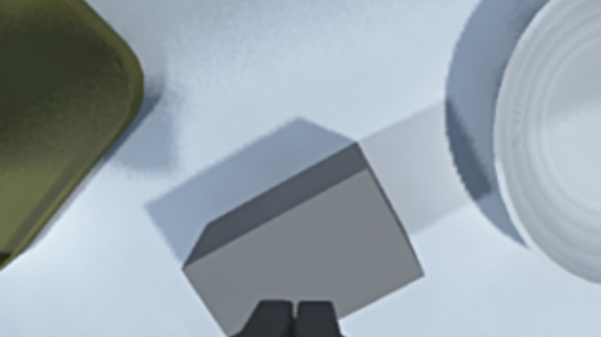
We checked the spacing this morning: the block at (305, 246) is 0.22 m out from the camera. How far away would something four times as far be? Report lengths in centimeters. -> 88 cm.
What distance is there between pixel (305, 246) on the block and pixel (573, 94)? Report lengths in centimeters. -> 14.2 cm.
